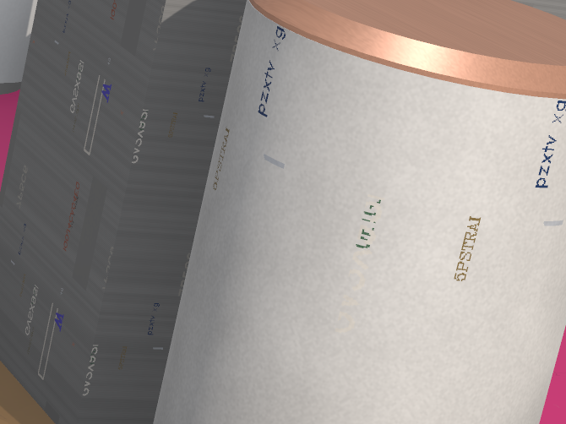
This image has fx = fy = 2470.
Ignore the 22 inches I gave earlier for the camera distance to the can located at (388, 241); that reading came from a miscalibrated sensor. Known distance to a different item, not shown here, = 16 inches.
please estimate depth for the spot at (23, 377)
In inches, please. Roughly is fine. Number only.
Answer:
21
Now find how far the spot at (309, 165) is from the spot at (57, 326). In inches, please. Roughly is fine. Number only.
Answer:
4
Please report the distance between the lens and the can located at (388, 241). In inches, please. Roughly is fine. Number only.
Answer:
17
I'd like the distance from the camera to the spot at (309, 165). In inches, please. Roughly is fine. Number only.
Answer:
17
